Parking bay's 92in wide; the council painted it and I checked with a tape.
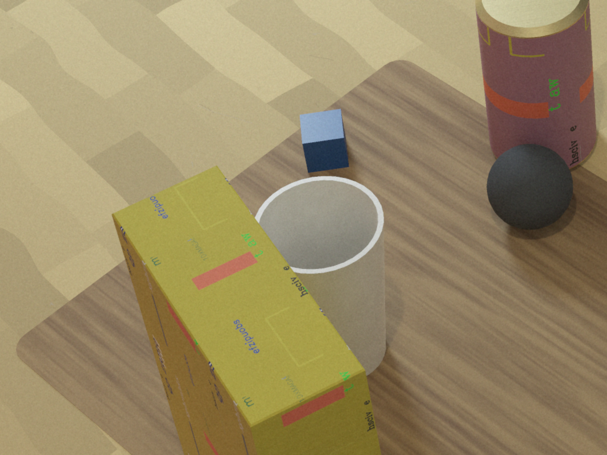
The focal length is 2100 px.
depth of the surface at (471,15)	55in
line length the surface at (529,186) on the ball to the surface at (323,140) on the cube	6in
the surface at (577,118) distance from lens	50in
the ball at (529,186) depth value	48in
